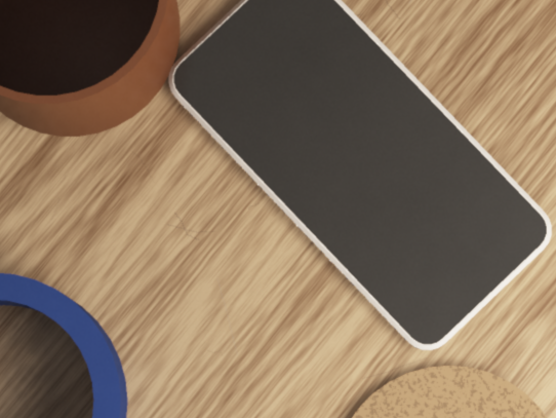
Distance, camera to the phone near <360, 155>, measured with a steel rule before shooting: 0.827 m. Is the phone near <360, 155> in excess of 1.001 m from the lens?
no

